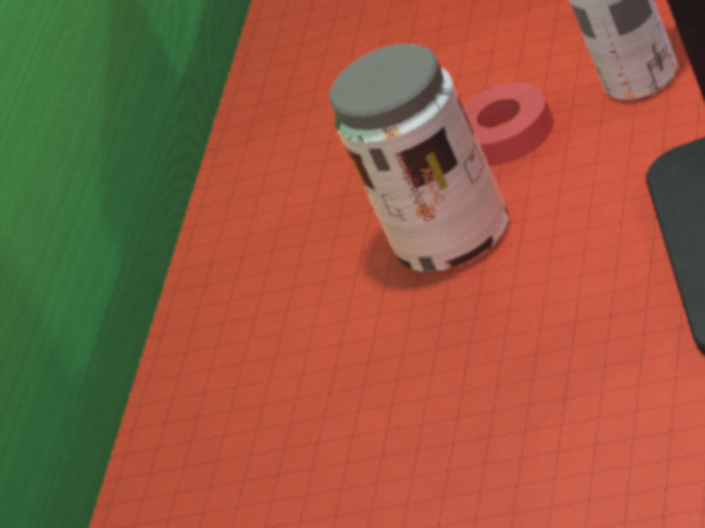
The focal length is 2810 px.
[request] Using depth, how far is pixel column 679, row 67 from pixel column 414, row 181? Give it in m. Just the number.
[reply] 0.24
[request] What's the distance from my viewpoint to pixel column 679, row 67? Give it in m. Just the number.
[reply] 1.92
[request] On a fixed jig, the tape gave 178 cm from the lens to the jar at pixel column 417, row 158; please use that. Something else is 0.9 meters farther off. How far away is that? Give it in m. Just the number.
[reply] 2.68
